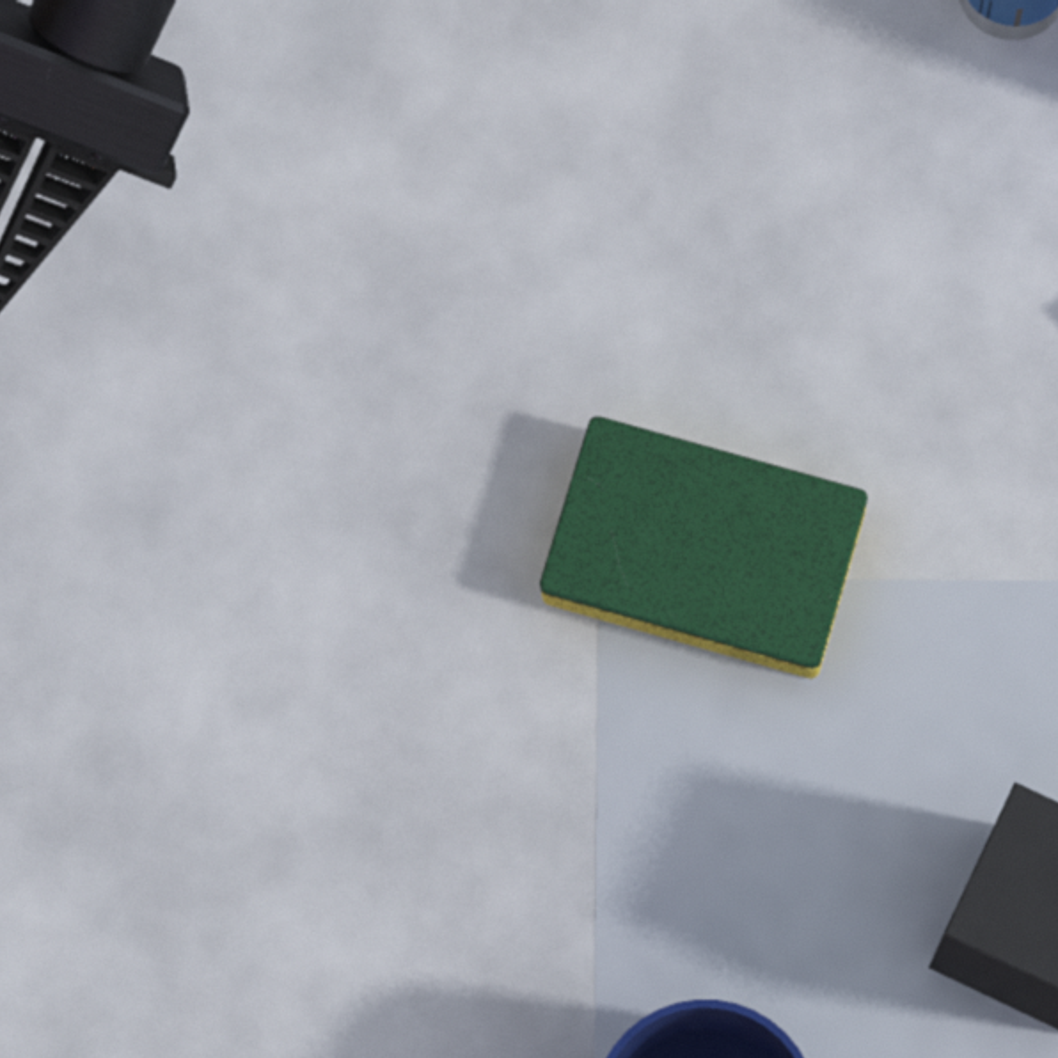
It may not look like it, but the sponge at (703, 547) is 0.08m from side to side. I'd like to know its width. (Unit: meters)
0.08m
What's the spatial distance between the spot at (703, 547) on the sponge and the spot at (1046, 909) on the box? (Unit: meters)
0.22m
